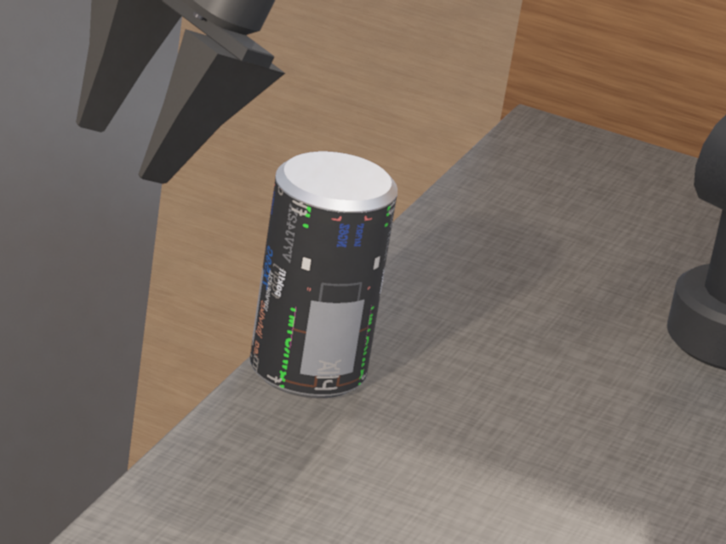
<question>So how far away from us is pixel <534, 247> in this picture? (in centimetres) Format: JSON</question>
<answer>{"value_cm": 163.9}</answer>
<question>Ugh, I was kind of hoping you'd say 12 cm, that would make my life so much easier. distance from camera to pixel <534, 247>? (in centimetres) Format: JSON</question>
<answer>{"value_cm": 163.9}</answer>
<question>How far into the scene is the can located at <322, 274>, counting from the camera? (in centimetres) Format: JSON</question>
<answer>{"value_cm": 139.6}</answer>
